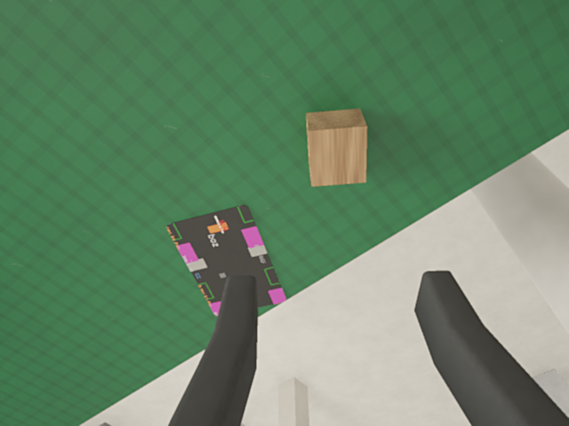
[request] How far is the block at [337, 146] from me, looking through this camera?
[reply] The camera is 8.7 inches from the block at [337, 146].
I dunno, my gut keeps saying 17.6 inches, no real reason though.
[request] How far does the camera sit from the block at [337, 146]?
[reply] 8.7 inches.
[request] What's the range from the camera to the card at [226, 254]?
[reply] Around 11.3 inches.
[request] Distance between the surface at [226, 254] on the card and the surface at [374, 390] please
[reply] I get 66.4 inches.
